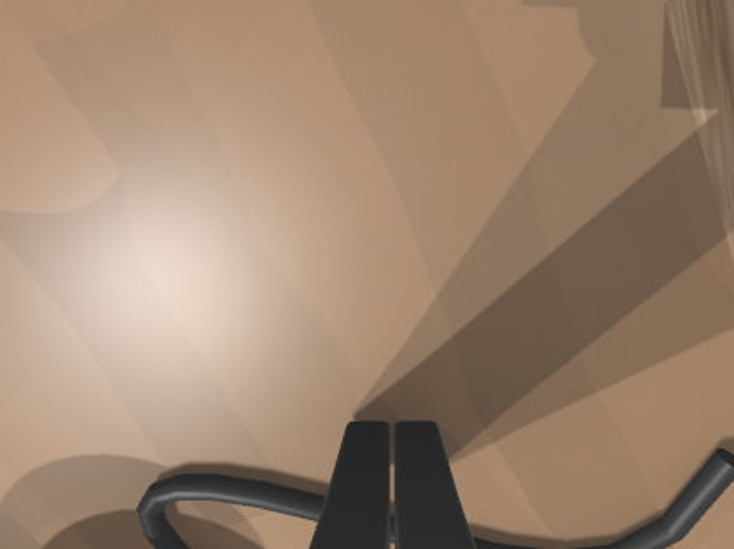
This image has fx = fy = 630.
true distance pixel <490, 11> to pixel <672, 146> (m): 0.04
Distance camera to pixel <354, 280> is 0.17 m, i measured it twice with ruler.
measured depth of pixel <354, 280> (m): 0.17
